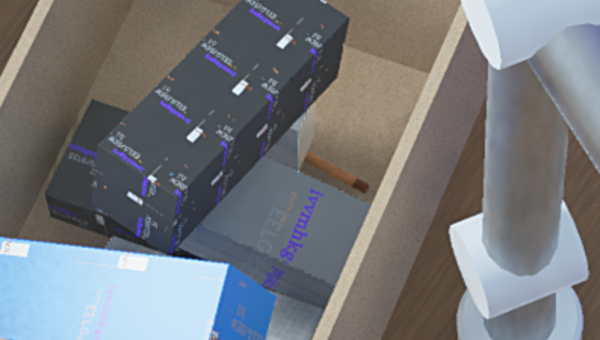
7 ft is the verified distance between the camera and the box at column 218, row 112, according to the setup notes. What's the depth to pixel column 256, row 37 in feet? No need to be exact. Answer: Depth: 7 ft.
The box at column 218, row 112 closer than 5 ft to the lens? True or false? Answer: False.
